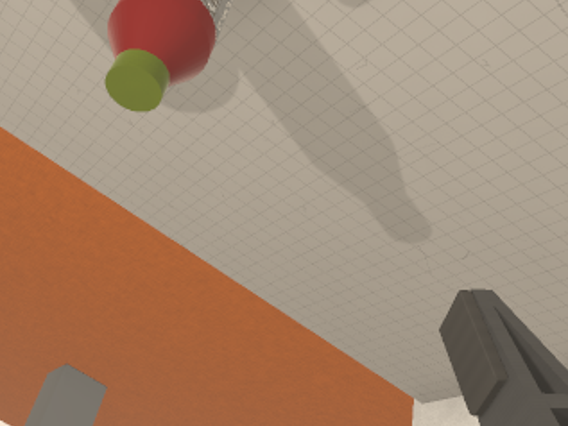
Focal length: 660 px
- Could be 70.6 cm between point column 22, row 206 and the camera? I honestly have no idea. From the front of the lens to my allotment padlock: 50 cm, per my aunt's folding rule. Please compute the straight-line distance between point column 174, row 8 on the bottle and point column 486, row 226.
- 32.1 cm
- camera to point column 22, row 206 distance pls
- 231.9 cm
